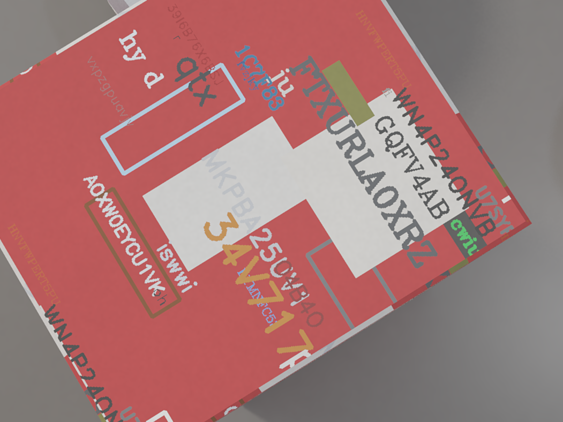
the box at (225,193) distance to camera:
17 cm
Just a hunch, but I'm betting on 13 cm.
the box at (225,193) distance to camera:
17 cm
